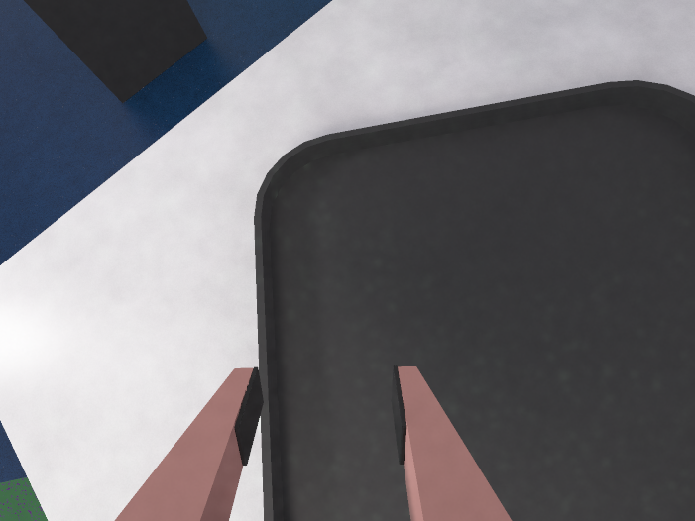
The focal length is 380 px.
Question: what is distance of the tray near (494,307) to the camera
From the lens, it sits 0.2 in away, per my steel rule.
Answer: It looks closer to 8.4 in, so I'd double-check that 0.2 in.

